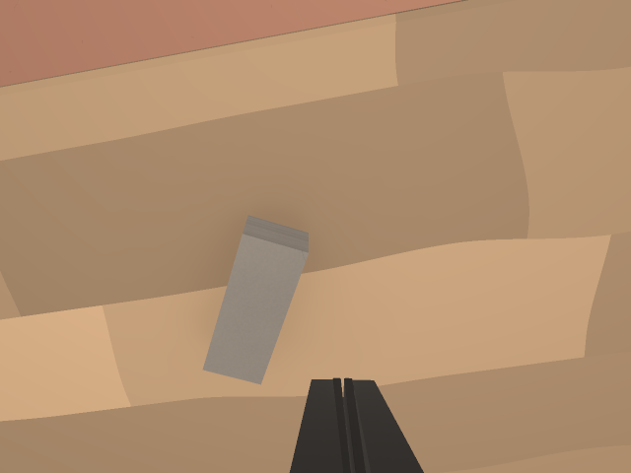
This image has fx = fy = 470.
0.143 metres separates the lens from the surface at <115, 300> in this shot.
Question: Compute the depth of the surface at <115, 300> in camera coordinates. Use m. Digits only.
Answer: 0.143

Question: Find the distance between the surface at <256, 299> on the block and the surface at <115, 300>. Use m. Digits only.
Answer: 0.047

